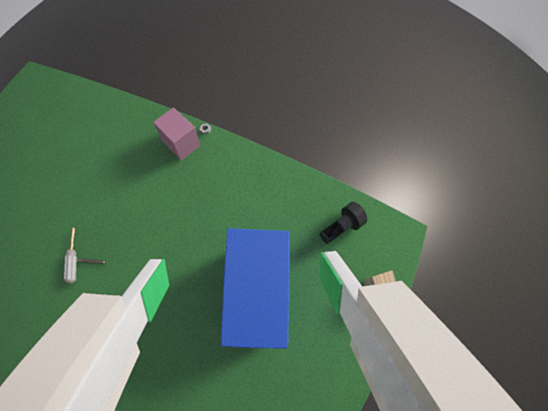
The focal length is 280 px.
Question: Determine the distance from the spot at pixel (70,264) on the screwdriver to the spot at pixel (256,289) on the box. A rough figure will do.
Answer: 29 cm.

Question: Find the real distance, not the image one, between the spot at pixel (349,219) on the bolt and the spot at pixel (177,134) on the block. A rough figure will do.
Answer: 27 cm.

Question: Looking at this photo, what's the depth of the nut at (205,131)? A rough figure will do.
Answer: 43 cm.

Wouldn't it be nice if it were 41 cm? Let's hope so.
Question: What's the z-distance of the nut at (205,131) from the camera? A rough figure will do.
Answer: 43 cm.

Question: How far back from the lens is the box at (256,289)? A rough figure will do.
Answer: 26 cm.

